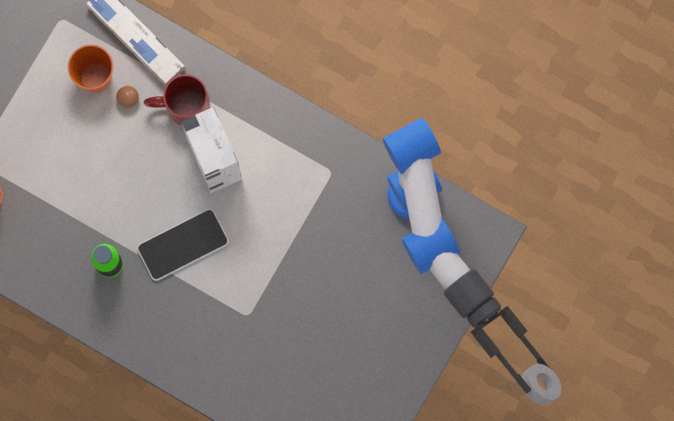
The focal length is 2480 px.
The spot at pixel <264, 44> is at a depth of 499 centimeters.
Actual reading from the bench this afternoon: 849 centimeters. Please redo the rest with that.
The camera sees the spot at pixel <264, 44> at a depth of 849 centimeters.
